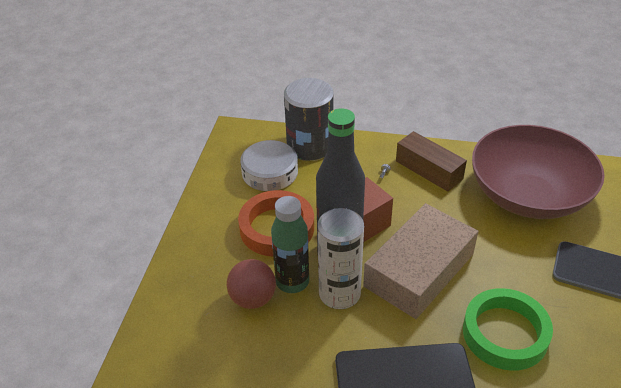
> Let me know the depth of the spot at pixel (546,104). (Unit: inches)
101.7 in.
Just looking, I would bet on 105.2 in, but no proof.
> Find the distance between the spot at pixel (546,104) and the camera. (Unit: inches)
101.7 in.
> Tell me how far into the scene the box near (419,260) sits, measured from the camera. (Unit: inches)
33.3 in.
